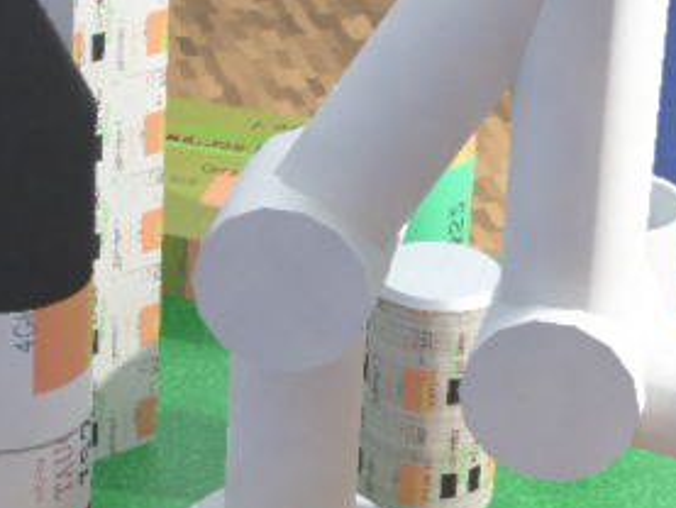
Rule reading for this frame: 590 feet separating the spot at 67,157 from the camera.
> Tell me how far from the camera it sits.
It looks closer to 4.8 feet, so I'd double-check that 590 feet.
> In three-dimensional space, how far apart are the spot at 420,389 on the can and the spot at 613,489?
Approximately 0.4 feet.
